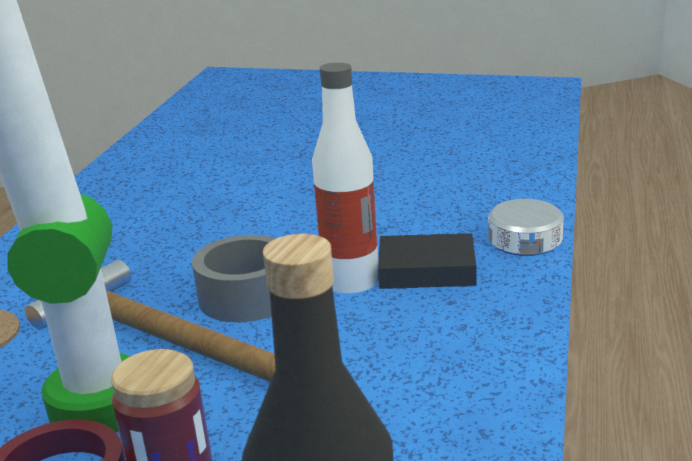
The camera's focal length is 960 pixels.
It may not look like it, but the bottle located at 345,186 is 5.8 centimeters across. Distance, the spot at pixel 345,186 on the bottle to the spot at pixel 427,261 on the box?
~12.5 centimeters
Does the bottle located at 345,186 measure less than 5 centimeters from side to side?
nope
